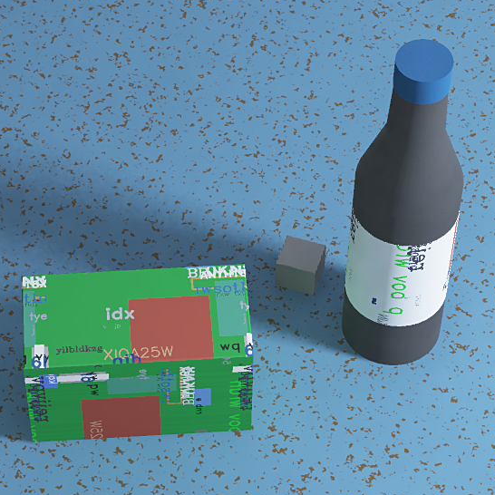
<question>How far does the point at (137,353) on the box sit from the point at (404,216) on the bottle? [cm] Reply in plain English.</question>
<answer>The 3D distance between the point at (404,216) on the bottle and the point at (137,353) on the box comes to 17 centimeters.</answer>
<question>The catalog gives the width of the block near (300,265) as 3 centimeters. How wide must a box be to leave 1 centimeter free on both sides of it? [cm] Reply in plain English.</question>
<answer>That would be 5 centimeters.</answer>
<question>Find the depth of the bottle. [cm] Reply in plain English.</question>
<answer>The distance from the camera to the bottle is 122 centimeters.</answer>
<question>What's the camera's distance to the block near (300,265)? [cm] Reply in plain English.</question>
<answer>Along the camera's viewing axis, the block near (300,265) is 136 centimeters out.</answer>
